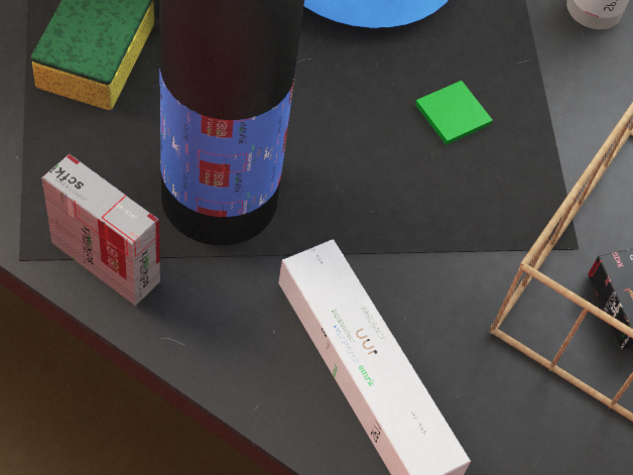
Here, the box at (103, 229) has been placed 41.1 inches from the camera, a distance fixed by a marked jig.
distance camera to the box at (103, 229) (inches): 41.1
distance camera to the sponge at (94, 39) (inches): 47.5
